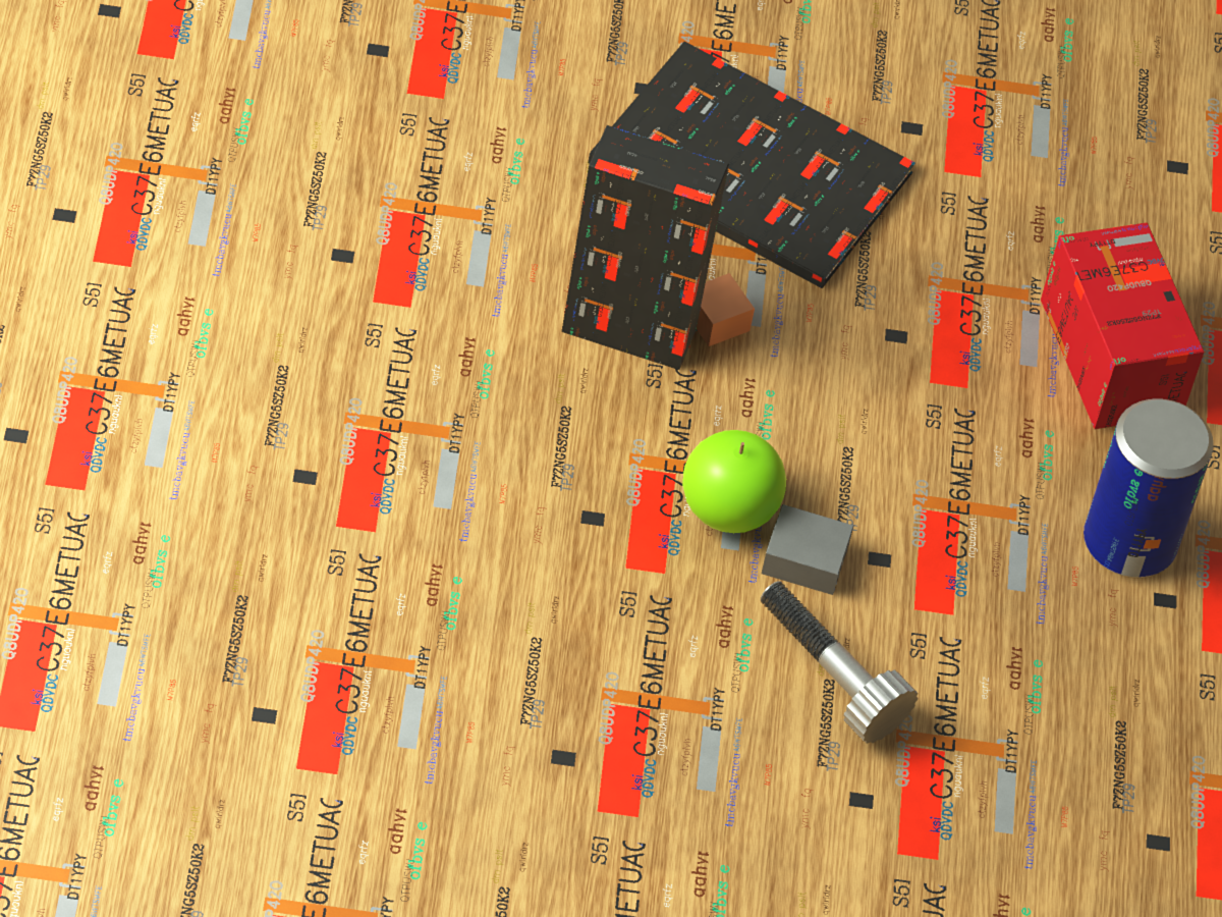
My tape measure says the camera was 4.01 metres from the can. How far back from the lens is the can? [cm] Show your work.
Depth = 401.0 cm (from the question)
Answer: 401.0 cm
